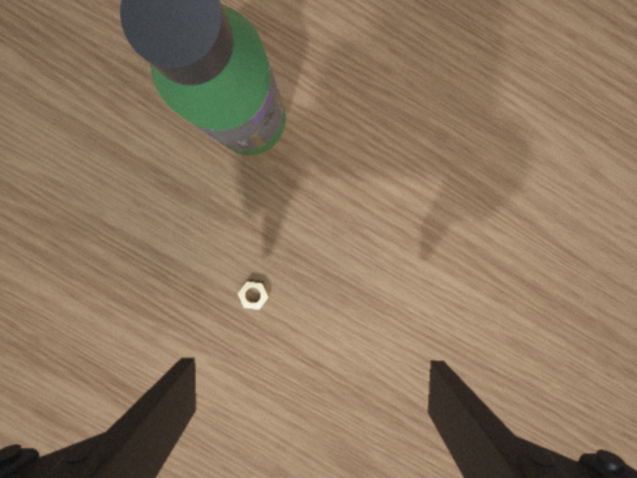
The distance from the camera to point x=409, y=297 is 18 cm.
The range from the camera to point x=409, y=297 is 18 cm.
